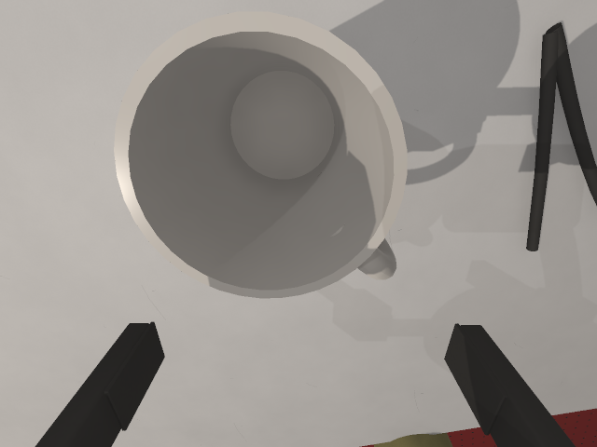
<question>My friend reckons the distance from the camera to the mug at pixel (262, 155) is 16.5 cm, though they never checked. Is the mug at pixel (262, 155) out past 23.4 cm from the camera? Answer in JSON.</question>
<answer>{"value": false}</answer>
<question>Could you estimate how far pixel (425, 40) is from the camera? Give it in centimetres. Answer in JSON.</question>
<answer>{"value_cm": 14.5}</answer>
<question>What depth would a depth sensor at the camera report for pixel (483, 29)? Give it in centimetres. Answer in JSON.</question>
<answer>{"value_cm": 14.3}</answer>
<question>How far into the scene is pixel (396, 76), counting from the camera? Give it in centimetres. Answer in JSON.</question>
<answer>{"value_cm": 15.2}</answer>
